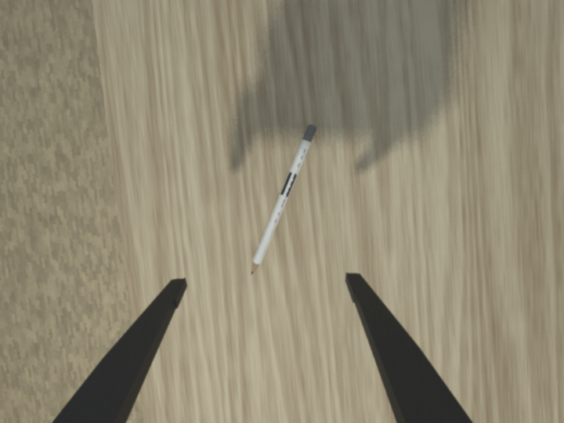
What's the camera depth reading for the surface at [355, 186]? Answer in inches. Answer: 9.5
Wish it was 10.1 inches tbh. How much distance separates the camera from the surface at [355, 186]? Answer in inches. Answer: 9.5
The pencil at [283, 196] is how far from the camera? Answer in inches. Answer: 9.3
